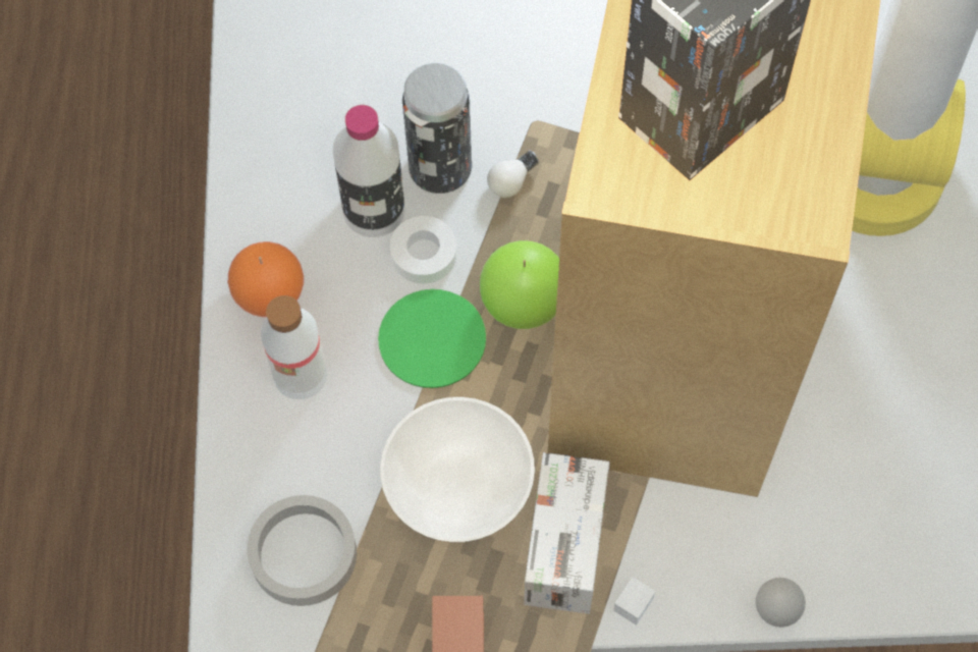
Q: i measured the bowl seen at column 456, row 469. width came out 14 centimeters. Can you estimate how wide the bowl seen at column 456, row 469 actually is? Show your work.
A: Actual size ≈ 14.0 cm, as given
There's nothing to calculate: the width is 14.0 cm.
